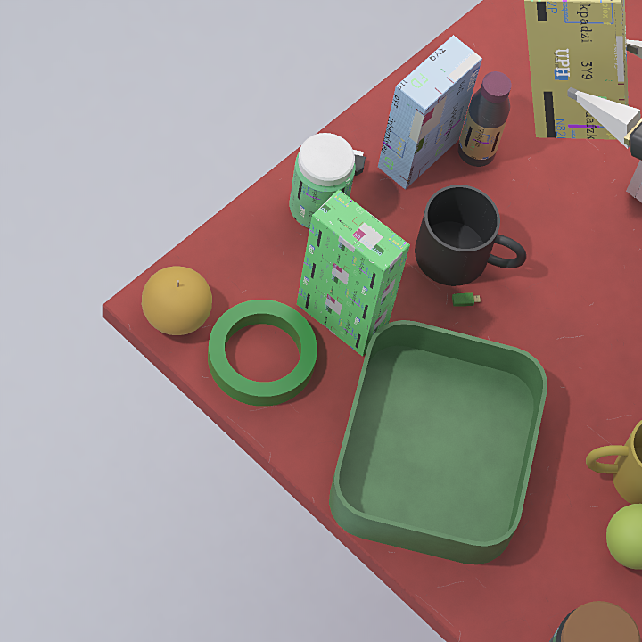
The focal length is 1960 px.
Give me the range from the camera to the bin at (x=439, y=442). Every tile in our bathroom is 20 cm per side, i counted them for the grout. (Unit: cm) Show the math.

True span ≈ 18.7 cm
Endpoints: (349, 419), (530, 466)
Span in the image = √((530 − 349)² + (466 − 419)²) = 187 px
Depth = focal length × true span / span in the image = 1960 × 18.7 / 187 = 196.0 cm
